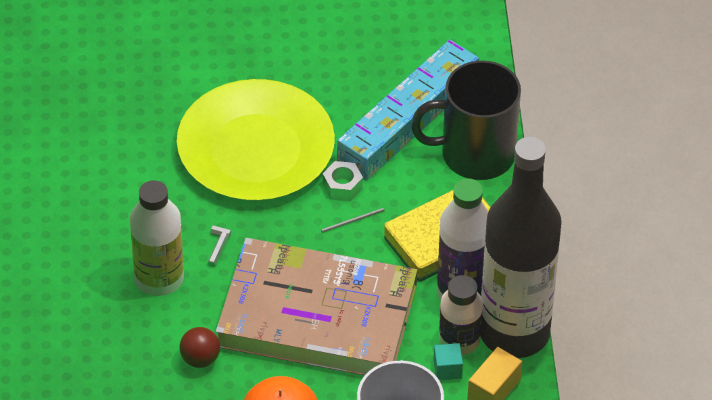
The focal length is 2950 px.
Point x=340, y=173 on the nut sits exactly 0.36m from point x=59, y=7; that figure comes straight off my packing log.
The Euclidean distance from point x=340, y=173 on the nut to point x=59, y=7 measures 0.36m.
